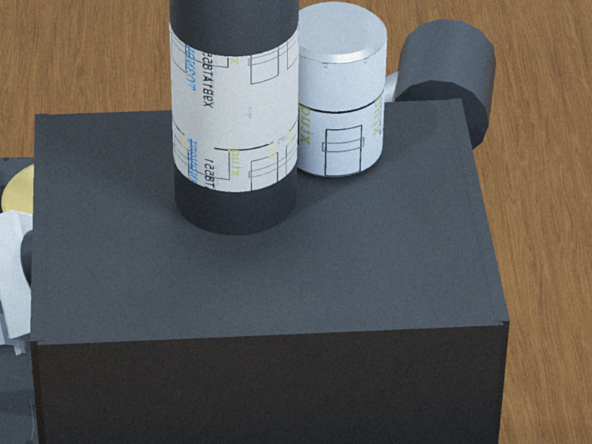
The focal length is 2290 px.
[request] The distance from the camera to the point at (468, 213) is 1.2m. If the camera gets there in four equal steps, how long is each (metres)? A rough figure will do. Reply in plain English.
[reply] Going by the figure you gave, it's 0.3m.
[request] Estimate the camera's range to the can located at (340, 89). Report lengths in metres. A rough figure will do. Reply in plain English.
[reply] 1.2m from the camera.
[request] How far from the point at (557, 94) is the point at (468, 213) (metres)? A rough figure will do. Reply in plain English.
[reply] 1.8m
